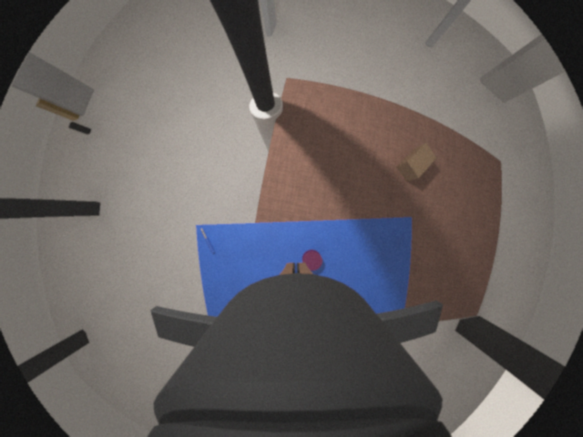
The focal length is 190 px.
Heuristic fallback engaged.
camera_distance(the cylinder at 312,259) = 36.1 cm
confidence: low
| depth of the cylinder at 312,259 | 45 cm |
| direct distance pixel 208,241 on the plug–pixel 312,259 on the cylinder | 27.2 cm |
